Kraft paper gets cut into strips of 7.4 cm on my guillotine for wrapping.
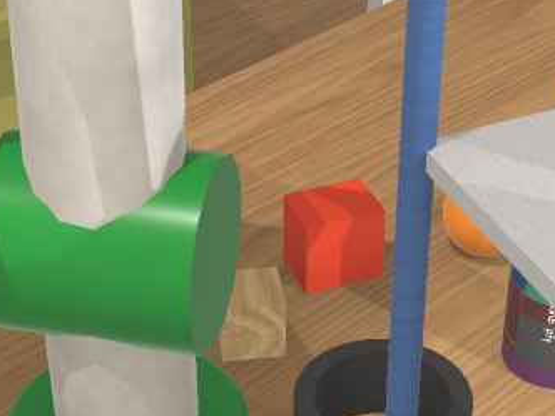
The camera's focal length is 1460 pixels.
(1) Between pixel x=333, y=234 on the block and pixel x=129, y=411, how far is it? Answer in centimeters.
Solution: 22.7
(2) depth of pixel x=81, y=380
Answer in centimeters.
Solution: 74.2
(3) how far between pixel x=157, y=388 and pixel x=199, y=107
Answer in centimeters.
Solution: 42.7
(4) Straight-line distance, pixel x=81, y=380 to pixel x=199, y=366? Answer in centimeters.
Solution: 10.9
